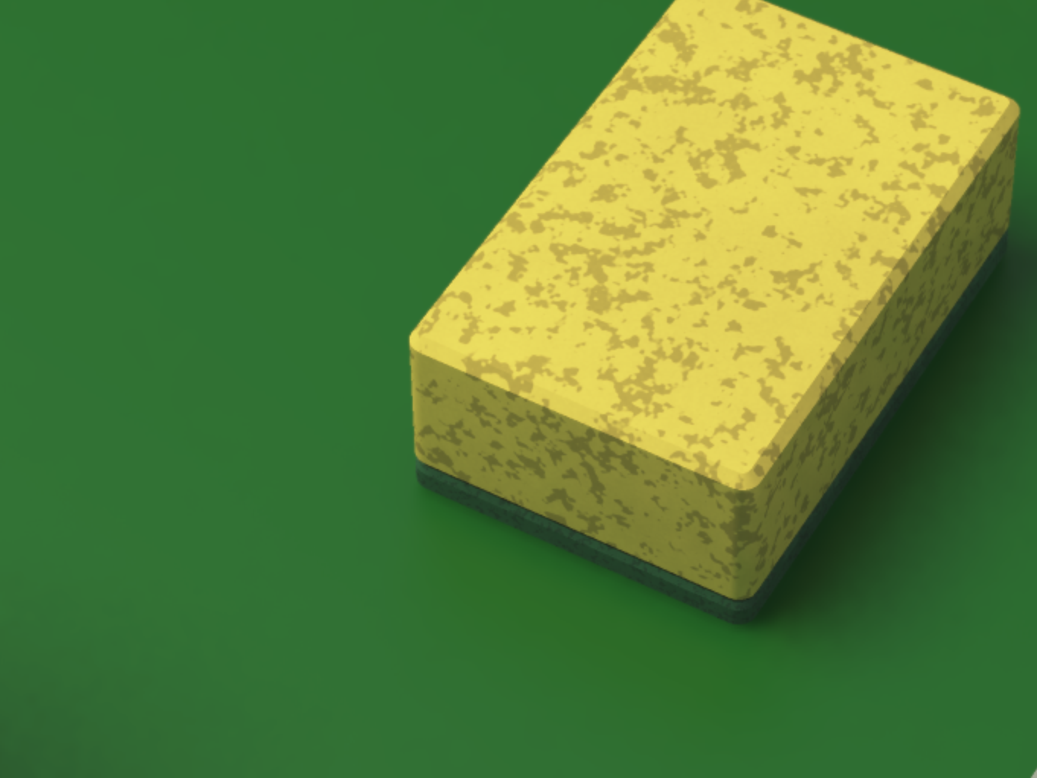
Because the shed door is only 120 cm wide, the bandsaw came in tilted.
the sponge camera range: 80.2 cm
